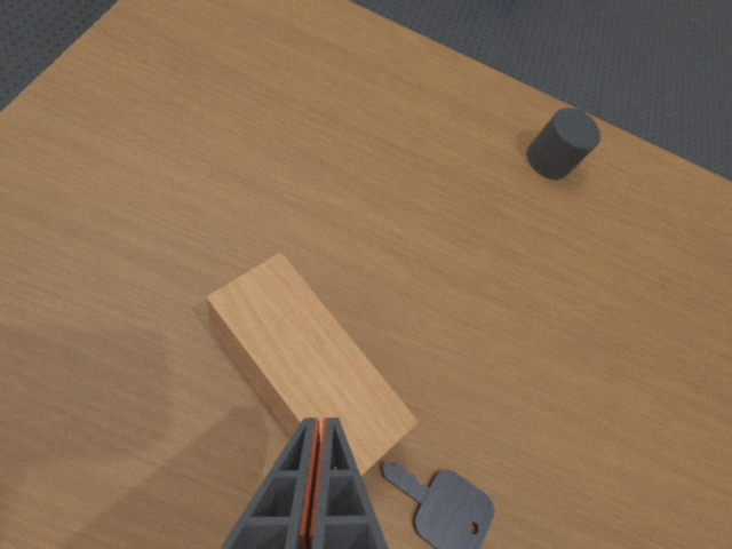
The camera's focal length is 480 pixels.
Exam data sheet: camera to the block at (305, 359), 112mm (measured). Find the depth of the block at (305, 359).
112mm
